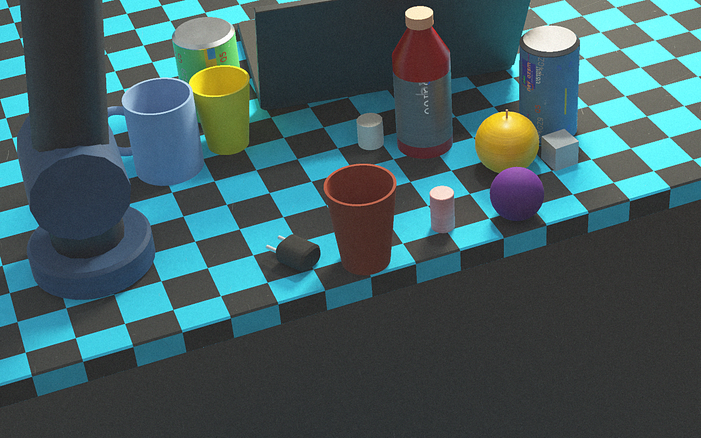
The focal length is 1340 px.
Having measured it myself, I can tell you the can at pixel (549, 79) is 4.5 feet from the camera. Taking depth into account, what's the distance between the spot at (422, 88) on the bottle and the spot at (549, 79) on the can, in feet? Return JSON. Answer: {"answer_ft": 0.4}
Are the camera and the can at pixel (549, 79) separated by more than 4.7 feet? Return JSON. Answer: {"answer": false}
